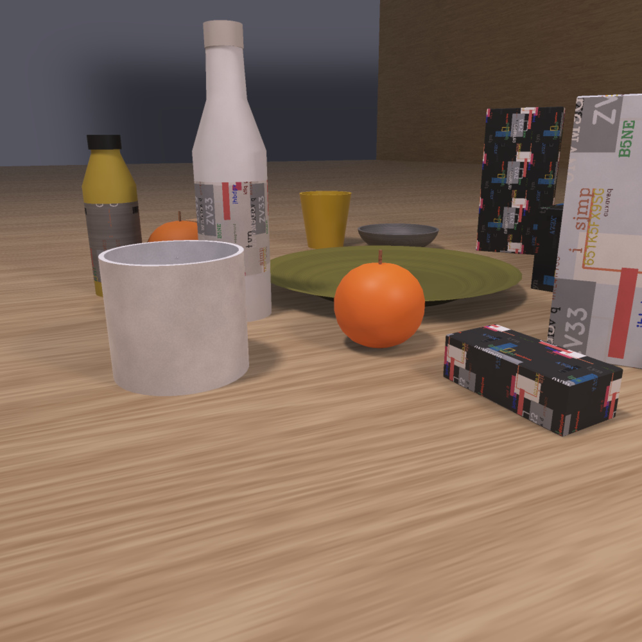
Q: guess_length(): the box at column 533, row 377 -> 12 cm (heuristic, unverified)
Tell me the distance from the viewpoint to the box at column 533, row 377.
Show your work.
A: Physical span ≈ 9.9 cm
Edges: (445, 351), (616, 410)
Span in the image = √((616 - 445)² + (410 - 351)²) = 181 px
Focal length ≈ 560 px
Distance from the camera = focal length · physical span / span in the image = 560 · 9.9 / 181 = 30.6 cm
